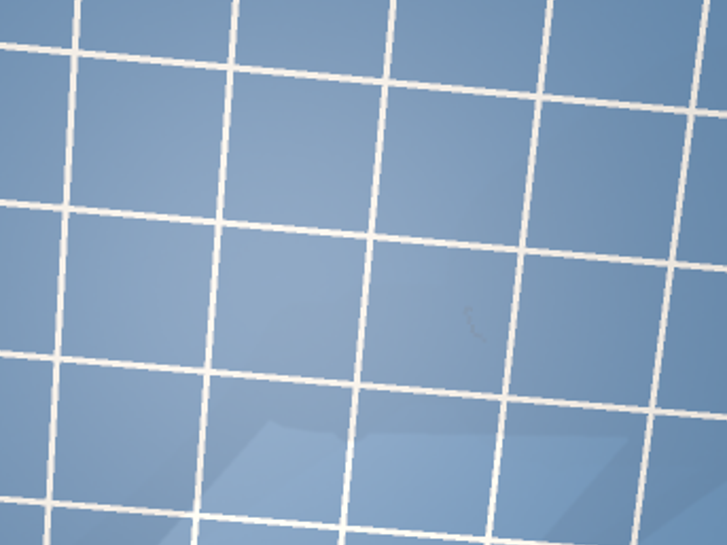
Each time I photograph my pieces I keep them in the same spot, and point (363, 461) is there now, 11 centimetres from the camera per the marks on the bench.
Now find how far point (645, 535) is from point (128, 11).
8.5 centimetres
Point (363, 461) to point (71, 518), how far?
3.5 centimetres
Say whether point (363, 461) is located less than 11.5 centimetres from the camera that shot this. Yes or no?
yes
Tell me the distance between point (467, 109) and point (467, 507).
4.6 centimetres
